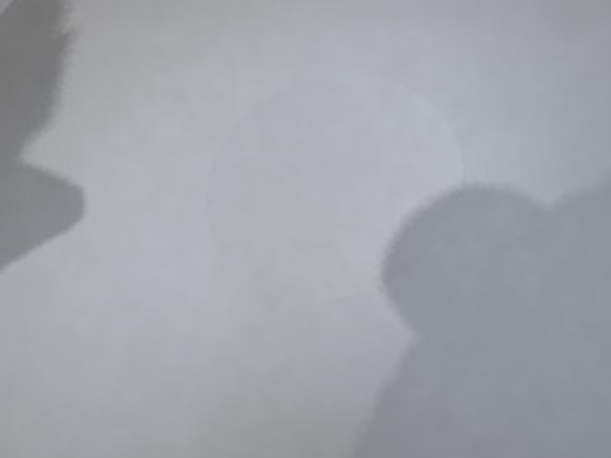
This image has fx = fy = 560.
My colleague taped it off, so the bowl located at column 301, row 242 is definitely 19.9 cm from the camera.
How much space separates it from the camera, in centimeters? It's 19.9 cm.
